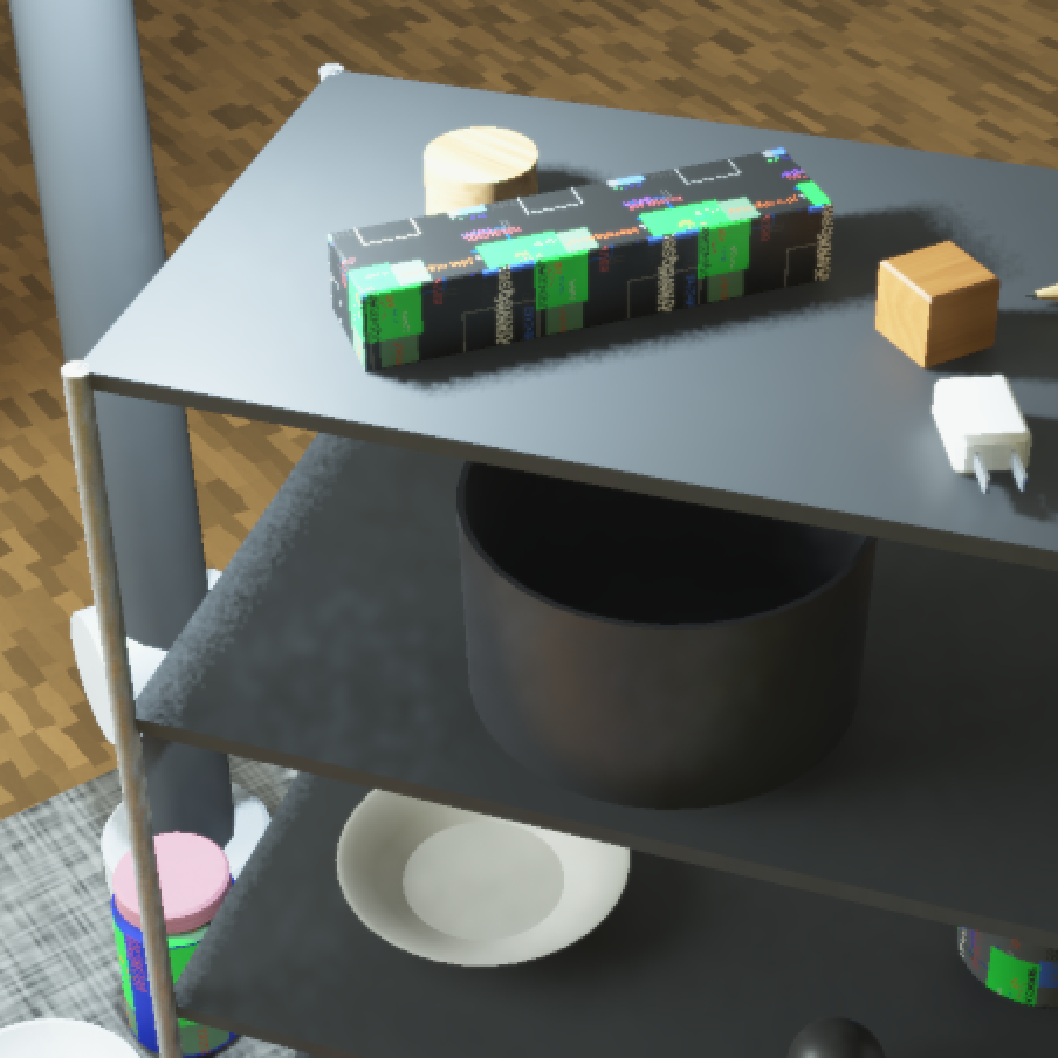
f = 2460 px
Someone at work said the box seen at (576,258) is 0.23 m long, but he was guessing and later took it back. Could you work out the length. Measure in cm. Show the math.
Depth: about 94.5 cm
Edge pixels: (333, 305), (832, 211)
Apparent size = sqrt((832 - 333)^2 + (305 - 211)^2) = 508 px
Real size = depth * apparent size / focal length = 94.5 * 508 / 2460 = 19.5 cm
